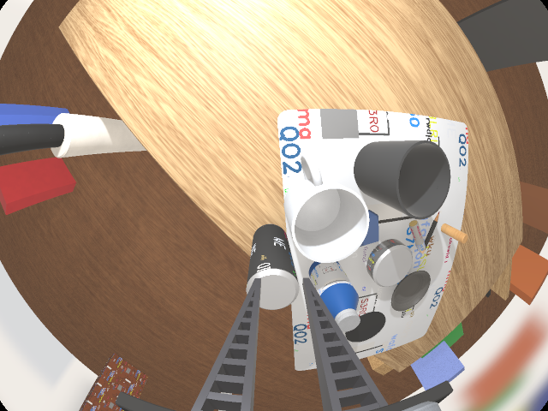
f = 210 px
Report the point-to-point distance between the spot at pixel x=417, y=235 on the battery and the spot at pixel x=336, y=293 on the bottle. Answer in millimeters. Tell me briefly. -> About 201 millimetres apart.
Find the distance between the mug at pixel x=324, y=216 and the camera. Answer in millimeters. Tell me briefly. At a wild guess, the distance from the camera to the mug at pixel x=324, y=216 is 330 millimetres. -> 312 millimetres from the camera.
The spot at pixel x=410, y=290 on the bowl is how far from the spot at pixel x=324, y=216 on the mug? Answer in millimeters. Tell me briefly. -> roughly 285 millimetres
